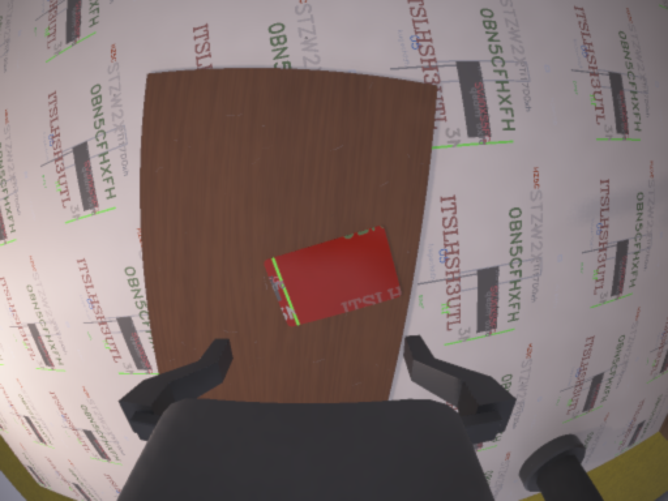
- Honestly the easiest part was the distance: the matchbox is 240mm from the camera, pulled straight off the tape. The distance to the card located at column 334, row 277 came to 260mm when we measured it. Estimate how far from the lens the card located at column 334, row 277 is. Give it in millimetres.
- Depth: 260mm.
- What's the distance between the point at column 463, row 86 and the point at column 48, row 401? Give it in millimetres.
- It comes to 620mm.
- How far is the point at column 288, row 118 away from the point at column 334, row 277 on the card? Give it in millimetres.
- I get 126mm.
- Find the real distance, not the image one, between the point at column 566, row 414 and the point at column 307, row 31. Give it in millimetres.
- Straight line: 495mm.
